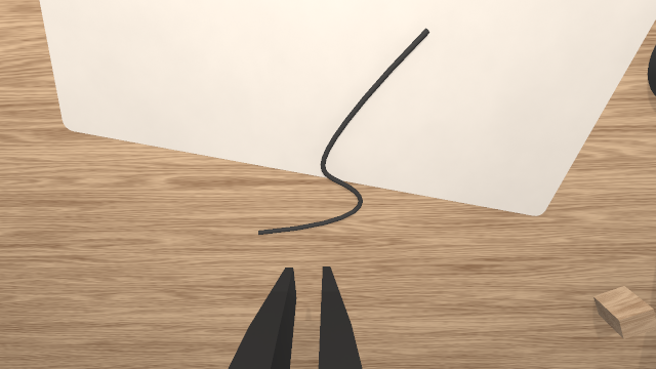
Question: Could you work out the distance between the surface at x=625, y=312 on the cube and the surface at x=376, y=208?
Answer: ~311 millimeters

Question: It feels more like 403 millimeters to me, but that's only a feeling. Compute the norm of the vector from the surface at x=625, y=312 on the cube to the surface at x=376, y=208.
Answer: ~311 millimeters

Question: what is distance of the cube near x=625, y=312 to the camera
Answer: ~328 millimeters

